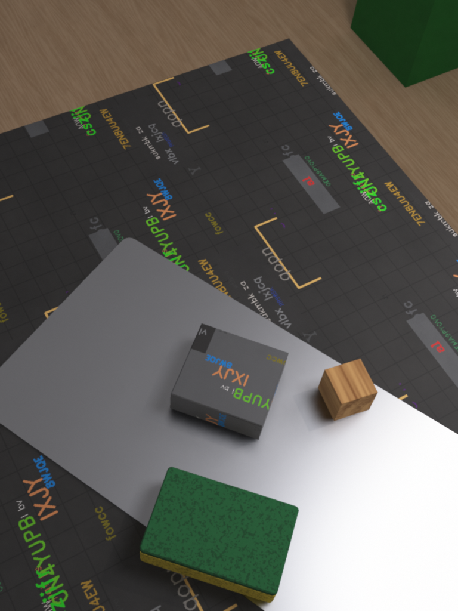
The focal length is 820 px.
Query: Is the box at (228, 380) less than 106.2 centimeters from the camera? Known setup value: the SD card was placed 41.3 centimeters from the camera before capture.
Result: Yep
